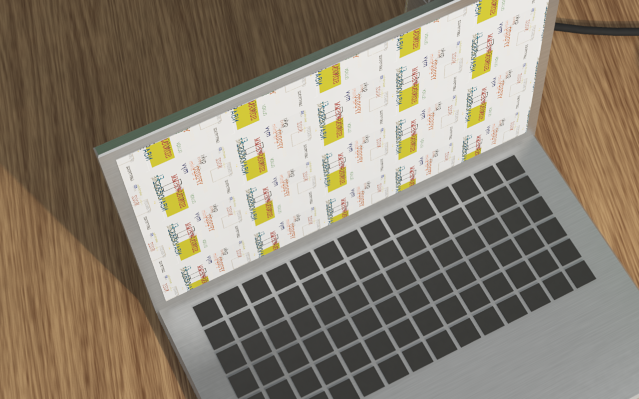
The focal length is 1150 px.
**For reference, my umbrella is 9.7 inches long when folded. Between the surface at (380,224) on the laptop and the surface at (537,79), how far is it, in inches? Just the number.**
6

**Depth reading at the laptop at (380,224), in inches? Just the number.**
32.6

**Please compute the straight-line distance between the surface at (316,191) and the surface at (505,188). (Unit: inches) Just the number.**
6

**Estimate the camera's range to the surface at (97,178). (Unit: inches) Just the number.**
33.7

